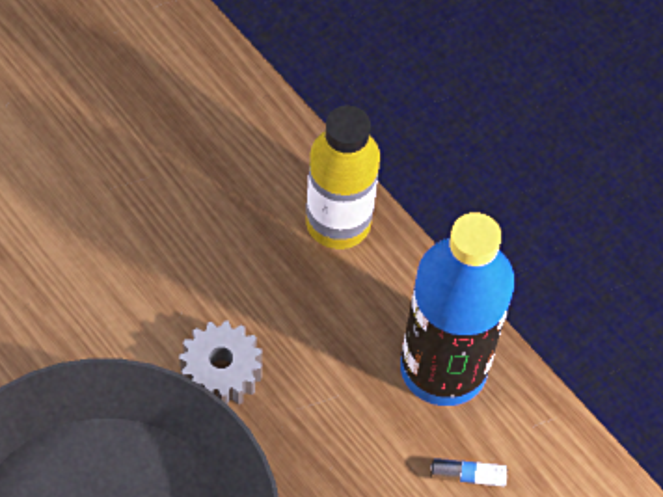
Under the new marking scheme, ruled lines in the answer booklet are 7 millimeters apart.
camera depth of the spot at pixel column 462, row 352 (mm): 1157
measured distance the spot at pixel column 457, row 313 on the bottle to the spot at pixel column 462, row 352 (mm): 52
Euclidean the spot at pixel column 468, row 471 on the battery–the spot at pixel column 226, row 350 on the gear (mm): 187
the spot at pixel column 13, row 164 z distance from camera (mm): 1311
